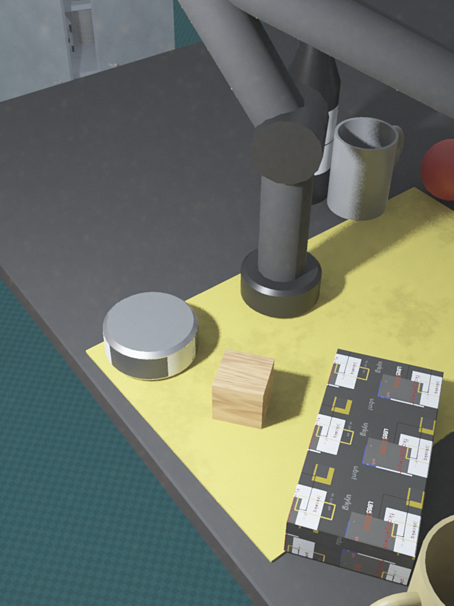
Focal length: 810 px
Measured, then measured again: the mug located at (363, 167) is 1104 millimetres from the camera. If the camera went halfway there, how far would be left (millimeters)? That comes to 552 millimetres.
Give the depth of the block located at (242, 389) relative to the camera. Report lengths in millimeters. The depth is 852 millimetres.
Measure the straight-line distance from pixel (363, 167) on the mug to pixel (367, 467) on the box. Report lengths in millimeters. Straight line: 473 millimetres.
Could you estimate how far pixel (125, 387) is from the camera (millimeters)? The camera is 926 millimetres from pixel (125, 387).
